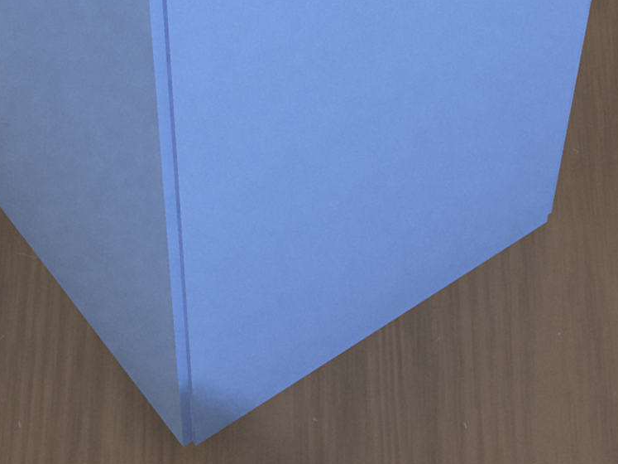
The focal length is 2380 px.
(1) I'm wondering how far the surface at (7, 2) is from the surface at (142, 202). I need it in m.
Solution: 0.121m
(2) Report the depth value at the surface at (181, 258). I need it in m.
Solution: 1.163m
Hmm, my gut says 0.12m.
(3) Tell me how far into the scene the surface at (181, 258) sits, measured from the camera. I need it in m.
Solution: 1.163m
